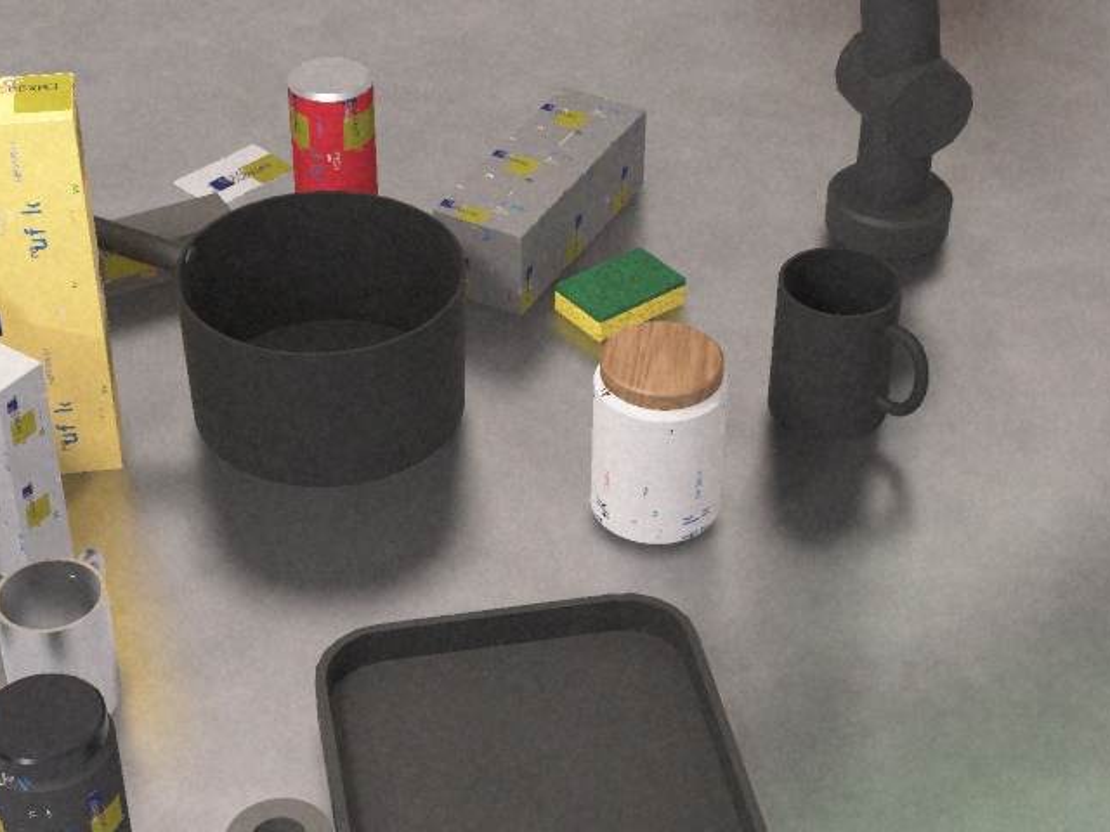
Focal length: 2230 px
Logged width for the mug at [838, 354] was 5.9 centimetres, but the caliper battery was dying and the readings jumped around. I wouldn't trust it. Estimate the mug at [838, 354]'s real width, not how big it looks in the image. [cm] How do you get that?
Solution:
Depth ≈ 154.4 cm
Edges: (774, 338), (924, 352)
Apparent size = √((924 − 774)² + (352 − 338)²) = 151 px
True size = depth × apparent size ÷ focal length = 154.4 × 151 ÷ 2230 = 10.5 cm
